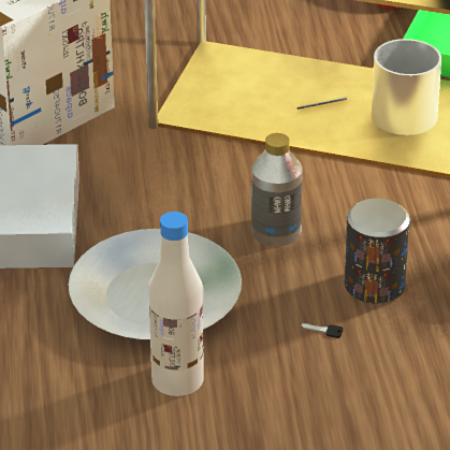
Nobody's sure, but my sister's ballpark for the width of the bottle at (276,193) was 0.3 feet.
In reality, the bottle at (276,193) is 0.2 feet wide.
